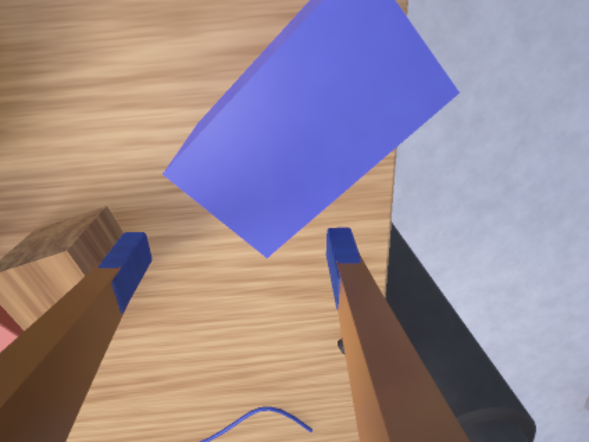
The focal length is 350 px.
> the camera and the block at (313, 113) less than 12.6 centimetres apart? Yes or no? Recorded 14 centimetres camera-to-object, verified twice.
no
